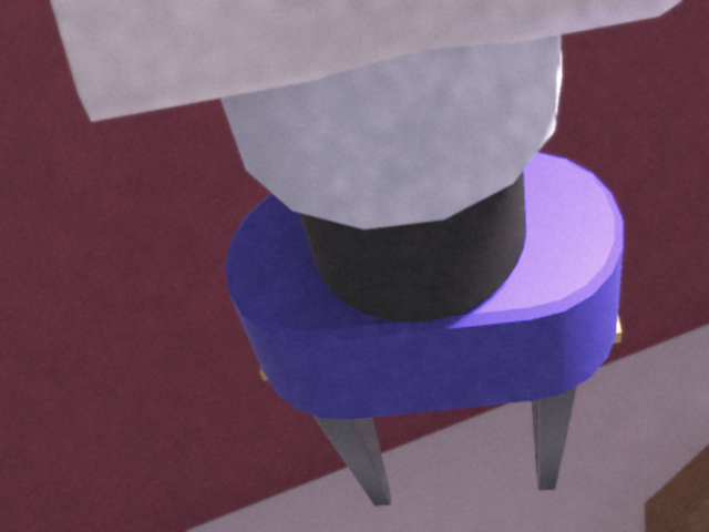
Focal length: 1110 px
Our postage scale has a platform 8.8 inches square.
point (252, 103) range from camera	7.6 inches.
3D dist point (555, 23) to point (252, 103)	2.1 inches.
